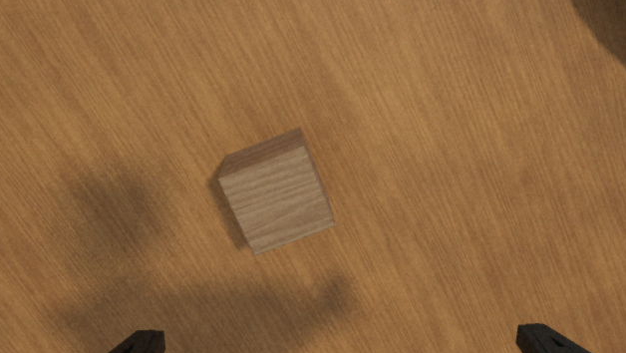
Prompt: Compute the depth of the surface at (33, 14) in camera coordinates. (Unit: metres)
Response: 0.221

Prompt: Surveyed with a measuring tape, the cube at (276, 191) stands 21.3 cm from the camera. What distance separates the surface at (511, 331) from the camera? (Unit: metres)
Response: 0.288

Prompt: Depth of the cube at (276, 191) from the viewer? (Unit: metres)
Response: 0.213

